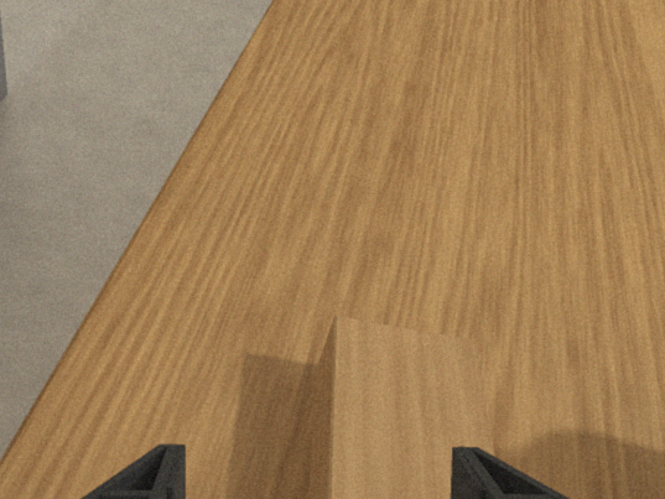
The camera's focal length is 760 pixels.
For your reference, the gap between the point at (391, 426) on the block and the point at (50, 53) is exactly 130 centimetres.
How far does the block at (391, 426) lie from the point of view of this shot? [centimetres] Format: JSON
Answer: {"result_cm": 15.4}
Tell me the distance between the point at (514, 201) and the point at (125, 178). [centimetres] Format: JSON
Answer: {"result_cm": 93.3}
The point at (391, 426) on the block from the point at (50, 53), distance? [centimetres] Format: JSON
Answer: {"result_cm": 130}
